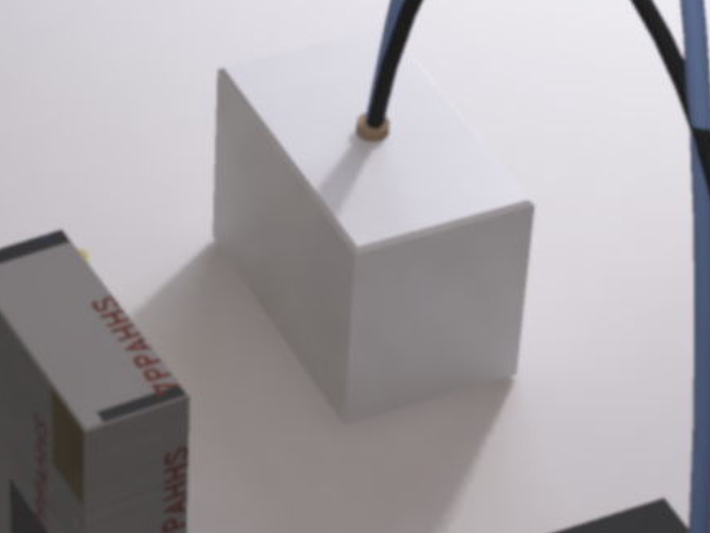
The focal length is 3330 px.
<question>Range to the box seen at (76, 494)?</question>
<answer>approx. 111.1 centimeters</answer>
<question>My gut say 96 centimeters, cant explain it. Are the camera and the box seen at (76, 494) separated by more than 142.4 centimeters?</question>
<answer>nope</answer>
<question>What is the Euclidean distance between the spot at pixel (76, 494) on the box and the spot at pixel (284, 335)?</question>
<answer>approx. 27.3 centimeters</answer>
